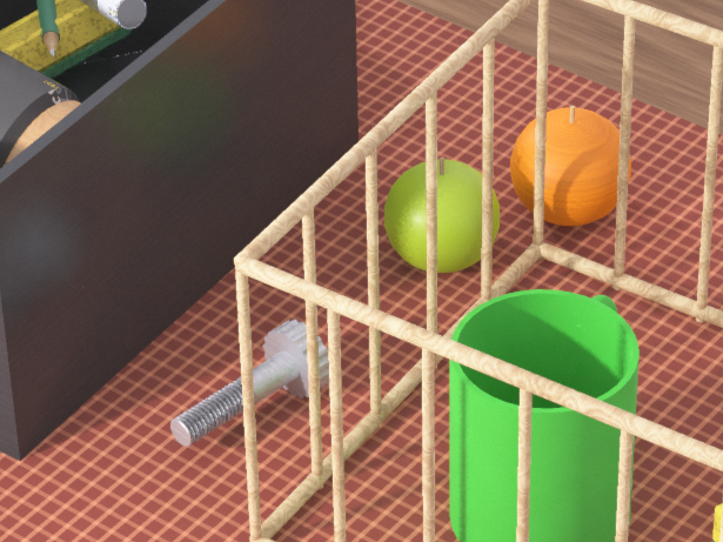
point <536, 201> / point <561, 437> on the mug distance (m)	0.24
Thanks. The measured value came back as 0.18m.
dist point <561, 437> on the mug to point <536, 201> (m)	0.18
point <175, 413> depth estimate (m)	1.17
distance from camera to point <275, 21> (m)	1.19
